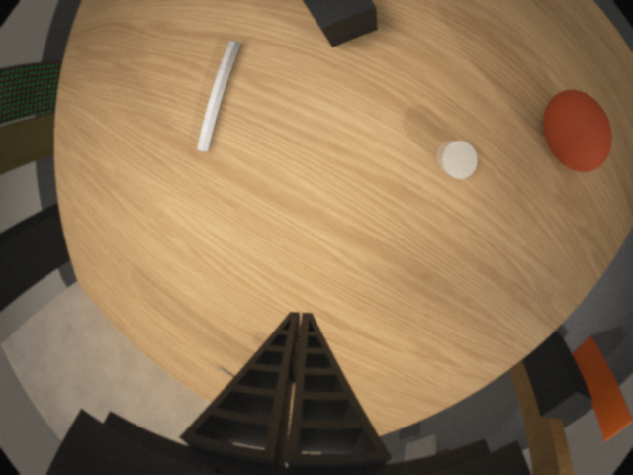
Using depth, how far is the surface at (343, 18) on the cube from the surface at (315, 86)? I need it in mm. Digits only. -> 49
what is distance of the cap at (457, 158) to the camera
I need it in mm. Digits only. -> 108
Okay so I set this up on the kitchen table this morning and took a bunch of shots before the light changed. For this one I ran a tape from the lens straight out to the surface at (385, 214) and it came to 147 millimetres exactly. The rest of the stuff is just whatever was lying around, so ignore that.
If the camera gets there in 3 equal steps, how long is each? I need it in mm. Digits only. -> 49
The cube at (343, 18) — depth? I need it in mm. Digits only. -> 78
